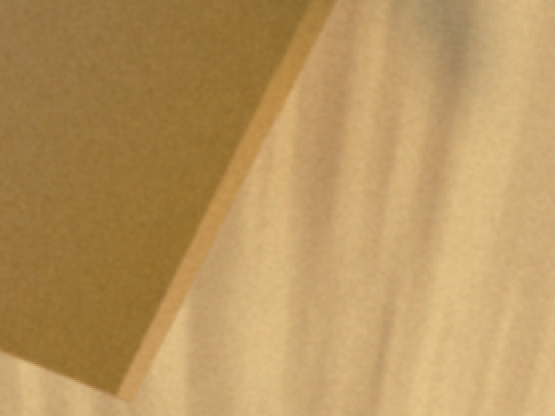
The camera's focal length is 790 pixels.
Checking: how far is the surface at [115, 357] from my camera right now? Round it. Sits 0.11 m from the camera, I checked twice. 0.11 m.
